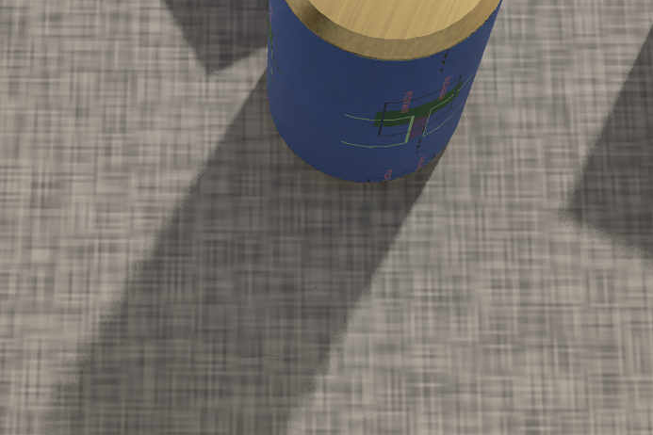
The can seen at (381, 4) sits 44.3 centimetres from the camera.
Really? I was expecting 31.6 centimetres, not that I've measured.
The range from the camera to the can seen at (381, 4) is 44.3 centimetres.
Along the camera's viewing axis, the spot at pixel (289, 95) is 50.8 centimetres out.
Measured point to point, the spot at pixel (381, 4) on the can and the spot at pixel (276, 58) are 6.4 centimetres apart.
